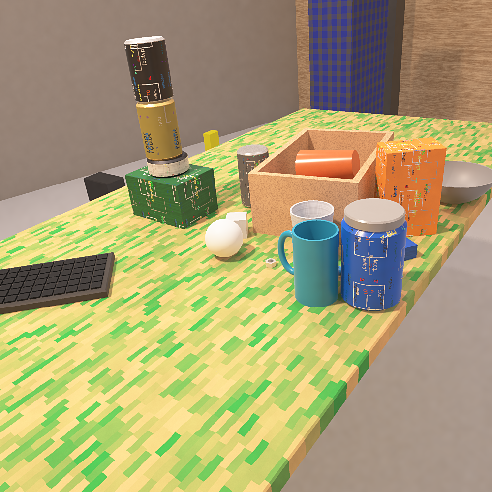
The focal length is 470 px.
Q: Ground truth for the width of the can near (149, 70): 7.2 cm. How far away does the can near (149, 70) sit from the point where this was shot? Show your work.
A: True span = 7.2 cm, as given
Opposite edges: (130, 73), (169, 67)
Span in the image = √((169 - 130)² + (73 - 67)²) = 39 px
Depth = focal length · true span / span in the image = 470 · 7.2 / 39 = 86.8 cm
